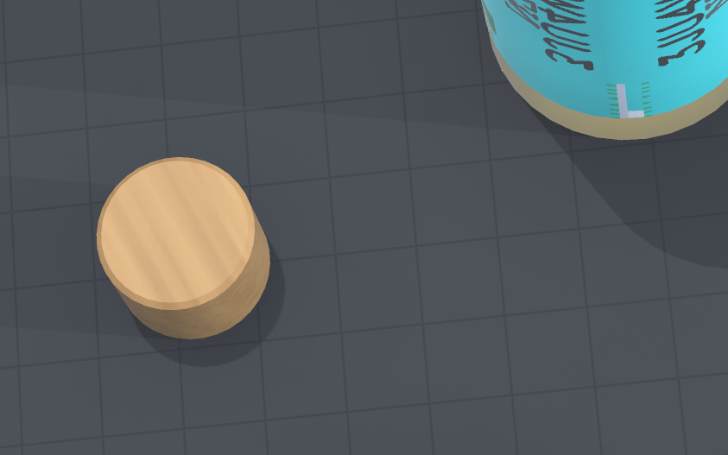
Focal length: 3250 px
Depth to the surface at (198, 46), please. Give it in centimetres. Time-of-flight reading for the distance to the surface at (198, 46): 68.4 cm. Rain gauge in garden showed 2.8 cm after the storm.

68.4

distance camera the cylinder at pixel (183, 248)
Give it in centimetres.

64.5

